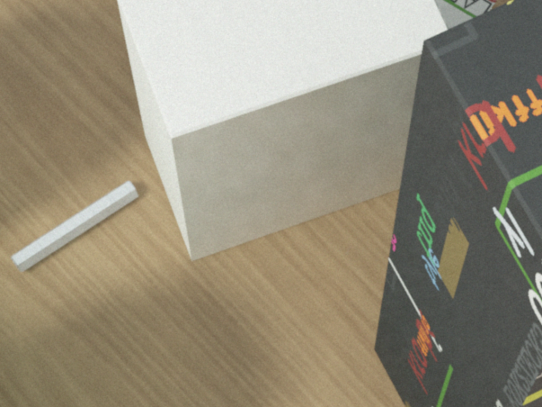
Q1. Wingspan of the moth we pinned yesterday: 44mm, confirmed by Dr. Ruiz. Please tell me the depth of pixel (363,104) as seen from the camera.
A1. Approximately 471mm.

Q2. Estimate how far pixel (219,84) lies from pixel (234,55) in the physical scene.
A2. Approximately 10mm.

